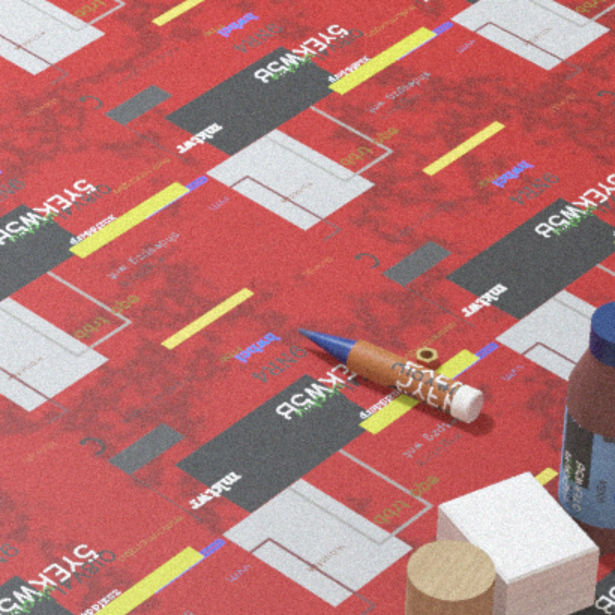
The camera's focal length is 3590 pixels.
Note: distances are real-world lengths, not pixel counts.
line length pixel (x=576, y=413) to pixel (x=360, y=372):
0.15 meters.
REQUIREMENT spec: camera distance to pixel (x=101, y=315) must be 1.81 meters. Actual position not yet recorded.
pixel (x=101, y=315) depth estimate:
1.68 meters.
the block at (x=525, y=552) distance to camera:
1.51 meters.
